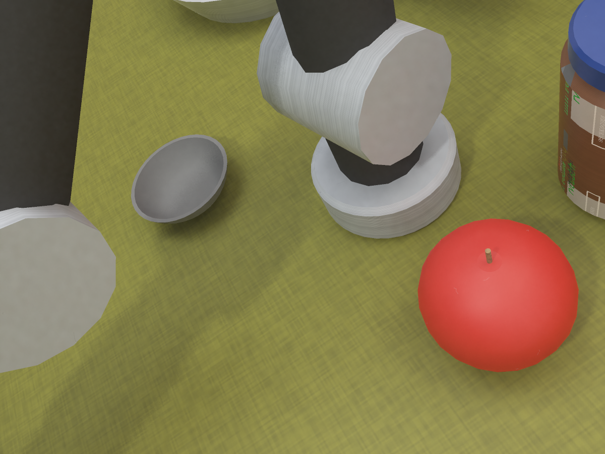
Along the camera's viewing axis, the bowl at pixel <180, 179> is 470 millimeters out.
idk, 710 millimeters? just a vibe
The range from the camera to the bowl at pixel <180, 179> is 470 millimeters.
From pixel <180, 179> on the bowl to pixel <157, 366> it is 154 millimeters.
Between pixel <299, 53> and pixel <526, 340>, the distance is 175 millimeters.
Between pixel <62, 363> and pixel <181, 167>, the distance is 173 millimeters.
